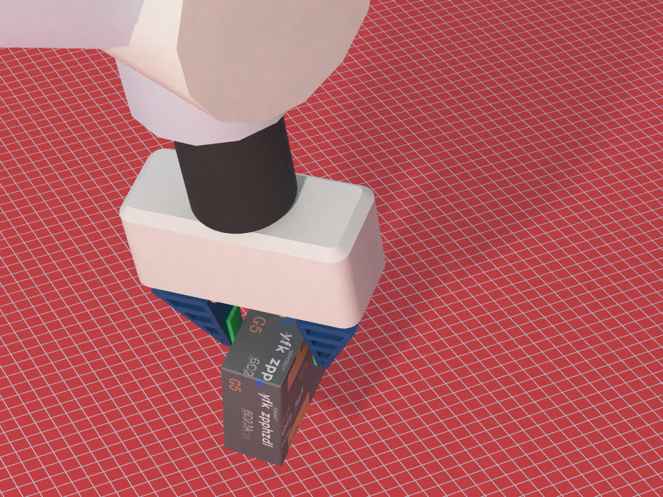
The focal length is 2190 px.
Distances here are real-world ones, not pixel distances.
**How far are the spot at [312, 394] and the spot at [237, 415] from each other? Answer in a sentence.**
A straight line from the spot at [312, 394] to the spot at [237, 415] would be 5.7 cm long.

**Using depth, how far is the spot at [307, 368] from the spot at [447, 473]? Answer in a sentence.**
The direct distance between the spot at [307, 368] and the spot at [447, 473] works out to 13.9 cm.

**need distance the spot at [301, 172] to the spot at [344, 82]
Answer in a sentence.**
Measured in 3D, the distance from the spot at [301, 172] to the spot at [344, 82] is 11.1 cm.

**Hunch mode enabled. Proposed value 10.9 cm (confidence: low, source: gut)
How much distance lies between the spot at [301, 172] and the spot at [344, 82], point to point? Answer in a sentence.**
Measured in 3D, the distance from the spot at [301, 172] to the spot at [344, 82] is 11.1 cm.

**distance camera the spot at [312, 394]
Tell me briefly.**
The depth at the spot at [312, 394] is 107.7 cm.

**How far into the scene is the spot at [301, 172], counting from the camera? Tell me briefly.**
The spot at [301, 172] sits 137.8 cm from the camera.

